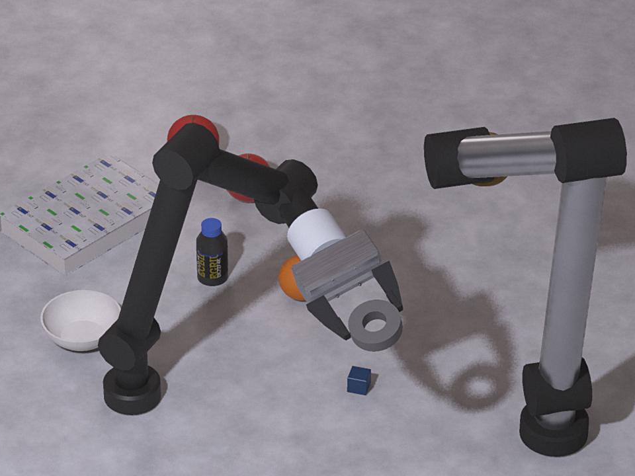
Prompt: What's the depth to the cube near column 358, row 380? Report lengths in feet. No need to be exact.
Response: 13 ft.

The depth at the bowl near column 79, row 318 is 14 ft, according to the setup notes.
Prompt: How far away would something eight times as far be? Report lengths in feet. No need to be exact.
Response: 112 ft.

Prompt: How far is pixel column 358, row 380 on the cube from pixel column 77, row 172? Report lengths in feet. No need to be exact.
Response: 2 ft.

